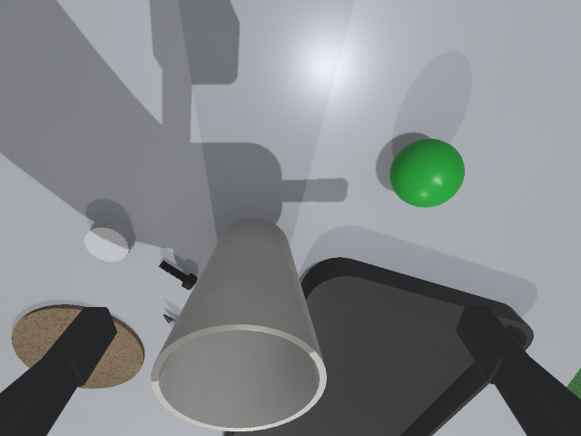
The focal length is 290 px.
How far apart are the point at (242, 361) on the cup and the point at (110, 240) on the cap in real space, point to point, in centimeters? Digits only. 11.5
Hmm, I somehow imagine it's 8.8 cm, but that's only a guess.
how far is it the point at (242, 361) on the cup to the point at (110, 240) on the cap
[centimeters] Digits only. 11.5
